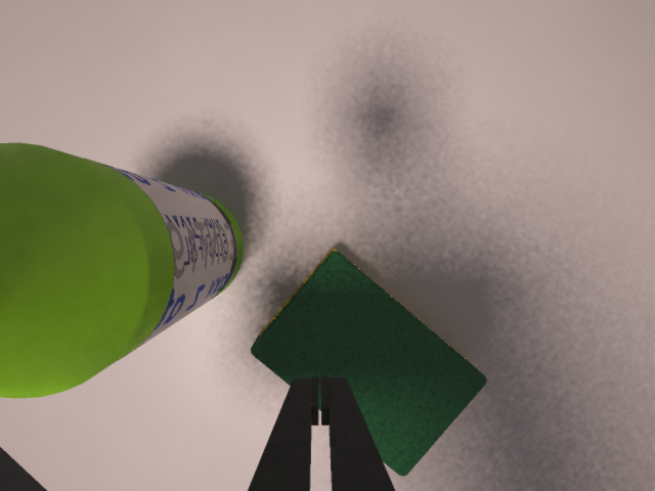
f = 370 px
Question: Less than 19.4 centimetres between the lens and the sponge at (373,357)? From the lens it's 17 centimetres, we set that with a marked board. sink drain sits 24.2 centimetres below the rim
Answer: Yes

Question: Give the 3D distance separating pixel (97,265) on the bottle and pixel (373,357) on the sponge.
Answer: Approx. 12.6 centimetres

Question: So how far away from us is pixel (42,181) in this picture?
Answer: Approx. 7.2 centimetres

